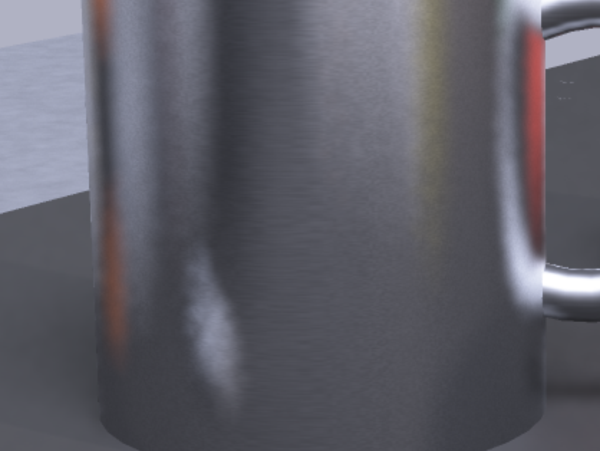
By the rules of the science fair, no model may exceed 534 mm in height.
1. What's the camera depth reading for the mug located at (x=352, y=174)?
401 mm
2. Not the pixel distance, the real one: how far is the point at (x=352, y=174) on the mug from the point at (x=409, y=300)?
25 mm
